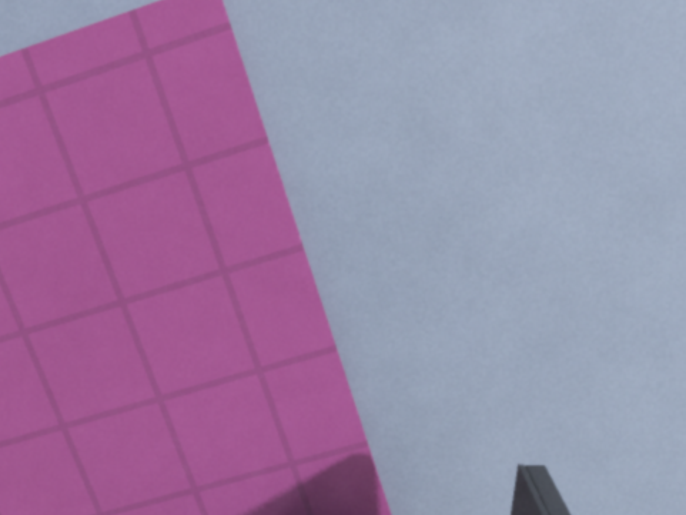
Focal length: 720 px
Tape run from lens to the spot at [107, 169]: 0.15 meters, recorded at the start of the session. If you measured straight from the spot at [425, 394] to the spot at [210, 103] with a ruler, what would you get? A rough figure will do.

0.08 meters

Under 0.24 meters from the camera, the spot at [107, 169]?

yes

